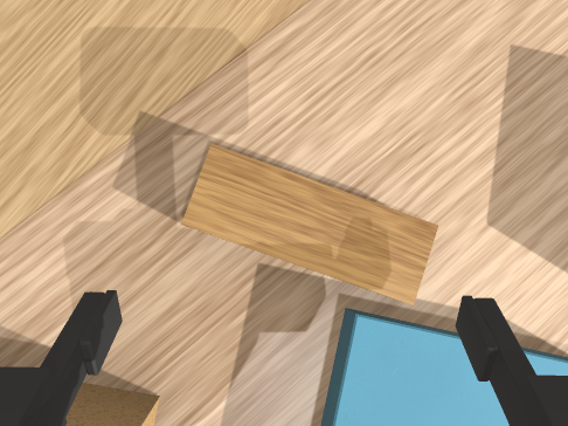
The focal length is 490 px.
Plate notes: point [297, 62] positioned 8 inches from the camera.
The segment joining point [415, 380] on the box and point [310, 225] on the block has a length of 3 inches.
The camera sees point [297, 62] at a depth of 8 inches.
